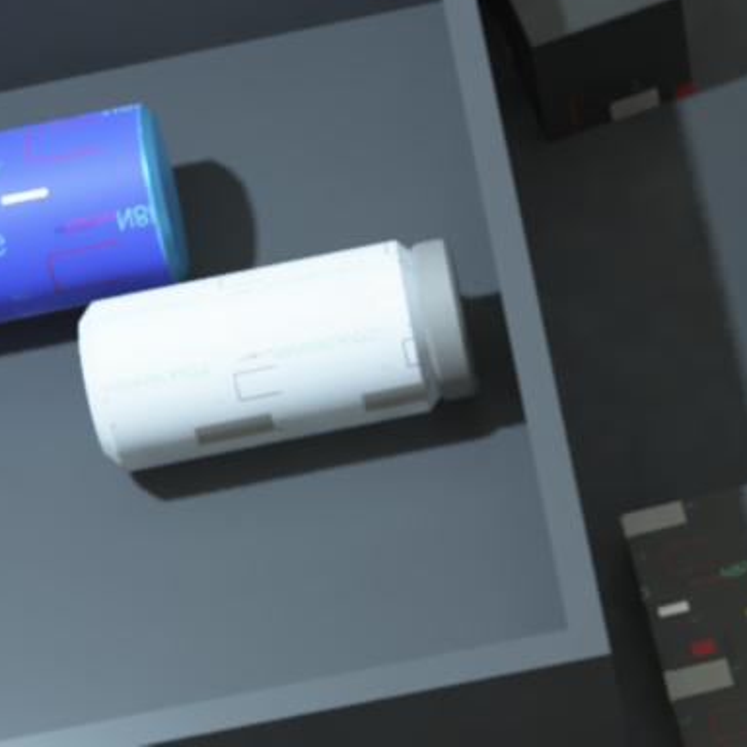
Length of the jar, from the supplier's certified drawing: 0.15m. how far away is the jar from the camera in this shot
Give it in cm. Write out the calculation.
Real size ≈ 15.0 cm (given)
Endpoints: (87, 392), (463, 315)
Size in the image = sqrt((463 - 87)^2 + (392 - 315)^2) = 384 px
Focal length ≈ 3770 px
Distance = focal length * real size / size in the image = 3770 * 15.0 / 384 = 147.3 cm
